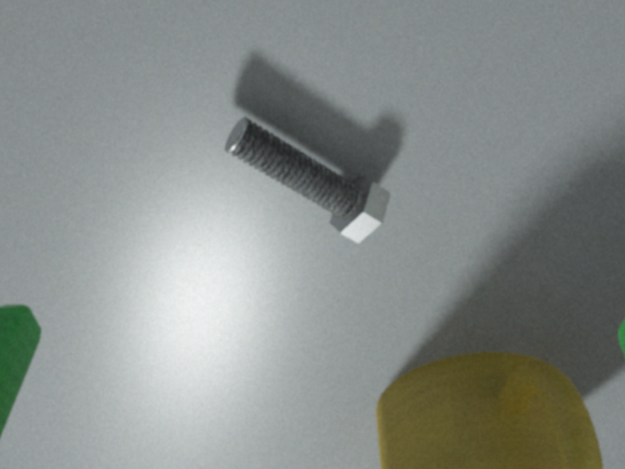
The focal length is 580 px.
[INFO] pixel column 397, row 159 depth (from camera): 154 mm
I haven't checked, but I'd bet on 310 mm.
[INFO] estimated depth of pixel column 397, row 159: 154 mm
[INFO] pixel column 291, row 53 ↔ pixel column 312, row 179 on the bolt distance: 30 mm
